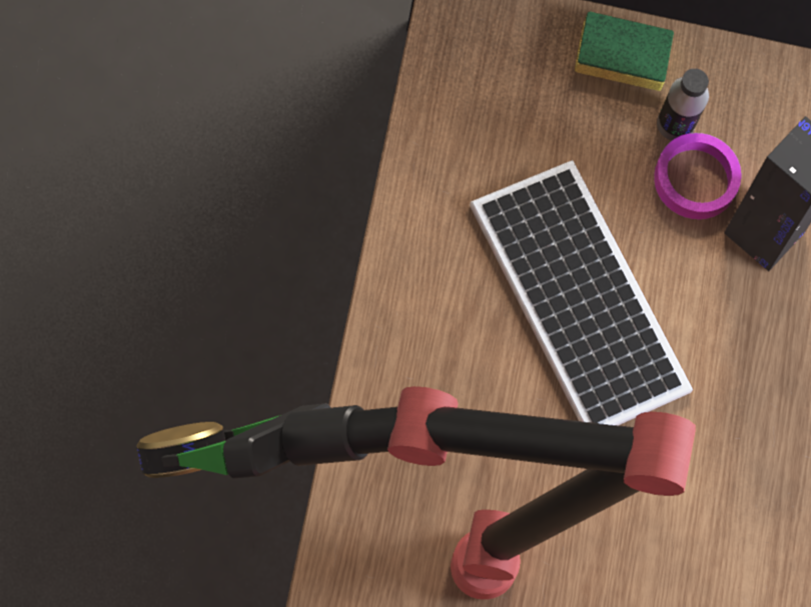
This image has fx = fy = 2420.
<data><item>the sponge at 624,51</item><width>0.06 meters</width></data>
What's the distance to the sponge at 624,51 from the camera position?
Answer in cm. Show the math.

Actual size = 6.0 cm (given)
Endpoints: (617, 81), (631, 21)
Size in the image = √((631 - 617)² + (81 - 21)²) = 62 px
Depth = focal length · actual size / size in the image = 2420 · 6.0 / 62 = 234.2 cm
